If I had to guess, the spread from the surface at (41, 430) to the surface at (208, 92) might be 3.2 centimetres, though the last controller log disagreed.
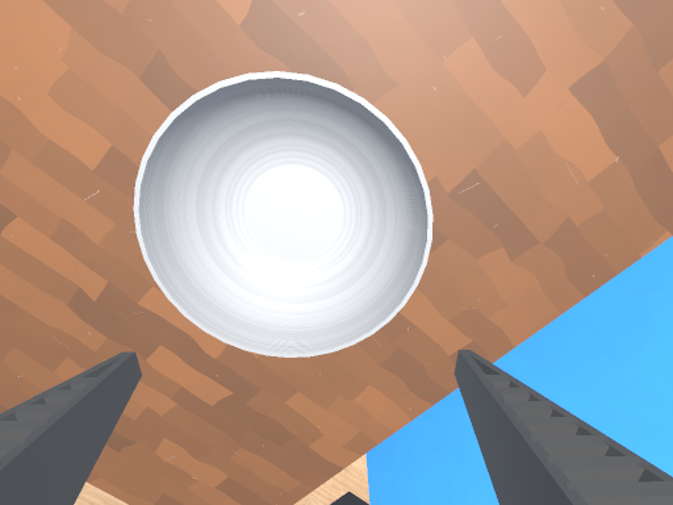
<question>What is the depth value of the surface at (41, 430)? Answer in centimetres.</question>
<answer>6.9</answer>
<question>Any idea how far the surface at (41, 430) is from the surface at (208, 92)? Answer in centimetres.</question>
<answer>16.3</answer>
